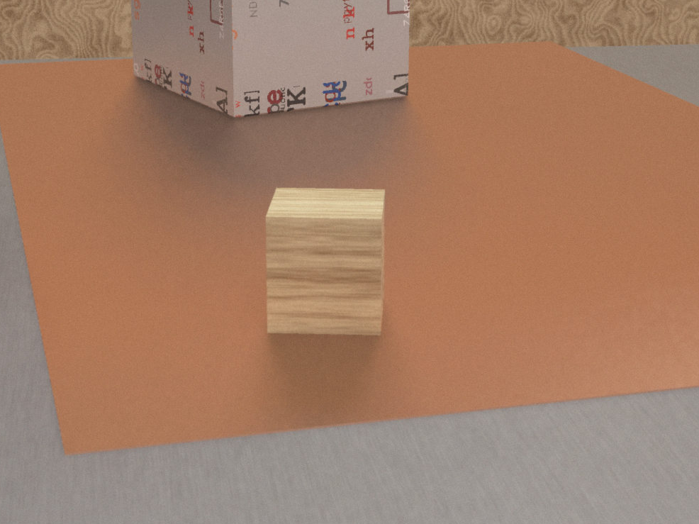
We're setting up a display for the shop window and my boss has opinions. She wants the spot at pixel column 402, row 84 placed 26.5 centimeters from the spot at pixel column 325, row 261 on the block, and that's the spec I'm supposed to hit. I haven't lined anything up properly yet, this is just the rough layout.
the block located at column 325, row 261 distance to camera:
40.1 centimeters
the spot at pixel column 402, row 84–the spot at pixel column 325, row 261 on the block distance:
31.1 centimeters
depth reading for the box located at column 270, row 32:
65.6 centimeters
